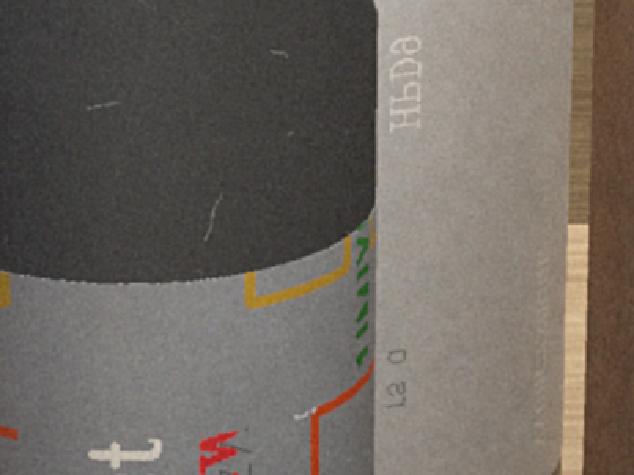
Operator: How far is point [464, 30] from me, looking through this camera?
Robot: 739mm
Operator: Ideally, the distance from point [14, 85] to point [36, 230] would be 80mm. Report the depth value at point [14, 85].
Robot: 643mm
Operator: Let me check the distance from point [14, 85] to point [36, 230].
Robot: 18mm
